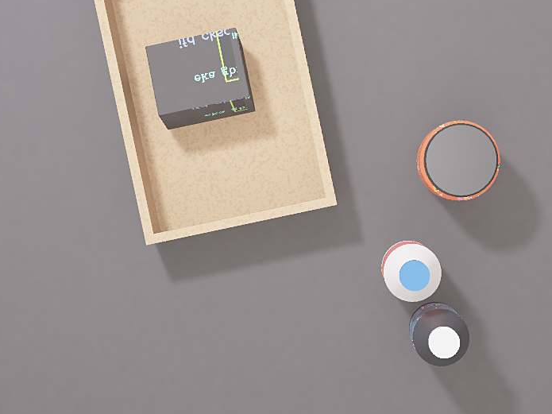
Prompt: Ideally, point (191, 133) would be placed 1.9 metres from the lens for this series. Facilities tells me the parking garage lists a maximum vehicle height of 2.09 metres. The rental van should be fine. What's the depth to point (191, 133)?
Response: 1.87 metres

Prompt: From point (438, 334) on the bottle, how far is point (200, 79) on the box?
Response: 0.36 metres

